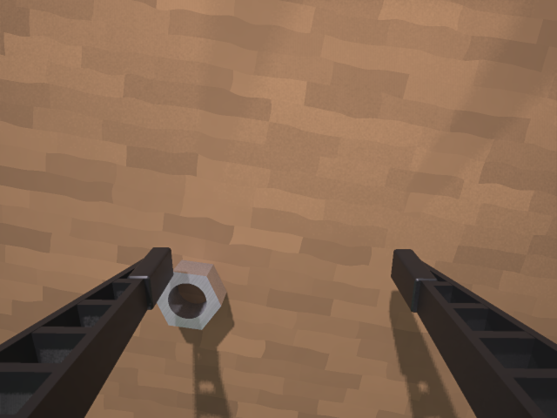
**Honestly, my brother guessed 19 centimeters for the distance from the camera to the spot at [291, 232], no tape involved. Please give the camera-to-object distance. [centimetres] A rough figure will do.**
16

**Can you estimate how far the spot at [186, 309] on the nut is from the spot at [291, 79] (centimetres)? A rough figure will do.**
11

